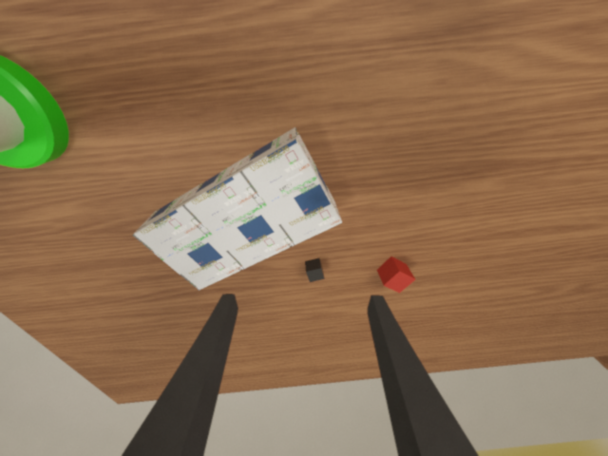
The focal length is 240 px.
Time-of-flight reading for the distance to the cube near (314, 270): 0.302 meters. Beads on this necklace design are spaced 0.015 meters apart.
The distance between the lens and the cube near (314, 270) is 0.302 meters.
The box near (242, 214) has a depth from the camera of 0.22 meters.
